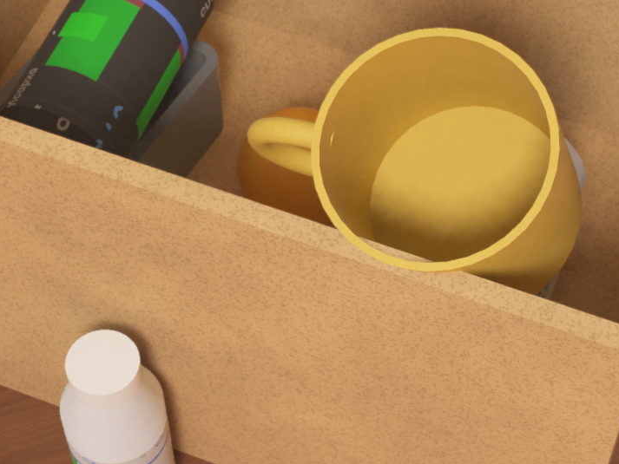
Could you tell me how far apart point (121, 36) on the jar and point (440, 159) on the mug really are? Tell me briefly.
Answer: Looks like 18cm.
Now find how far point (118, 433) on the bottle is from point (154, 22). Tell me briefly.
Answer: 20cm
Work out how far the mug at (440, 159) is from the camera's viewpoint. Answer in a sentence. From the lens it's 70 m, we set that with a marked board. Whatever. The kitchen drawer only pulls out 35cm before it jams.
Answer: I think there's been a mix-up: it looks like 70cm, not 70 m.
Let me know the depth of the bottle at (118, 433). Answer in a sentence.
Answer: The depth is 71cm.
